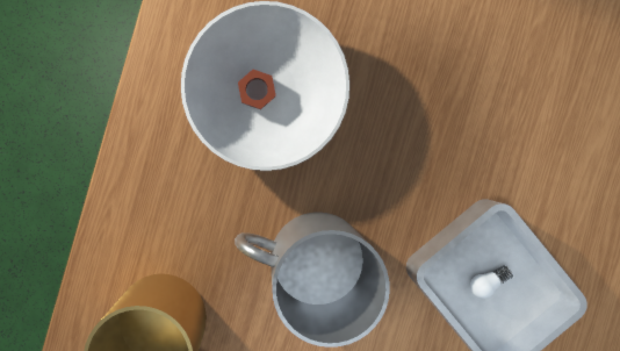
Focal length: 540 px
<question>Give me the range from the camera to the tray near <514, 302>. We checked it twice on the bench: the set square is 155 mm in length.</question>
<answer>544 mm</answer>
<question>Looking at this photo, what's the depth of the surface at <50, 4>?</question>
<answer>1313 mm</answer>
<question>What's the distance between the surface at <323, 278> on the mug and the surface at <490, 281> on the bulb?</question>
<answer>154 mm</answer>
